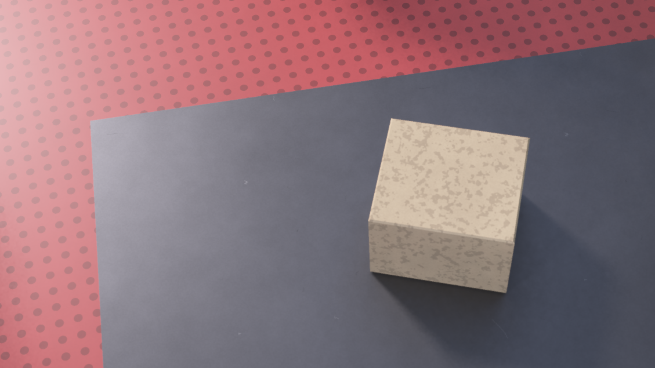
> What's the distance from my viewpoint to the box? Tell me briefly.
I'd estimate 543 millimeters.
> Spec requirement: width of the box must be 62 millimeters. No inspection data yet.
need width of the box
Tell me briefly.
66 millimeters, roughly.
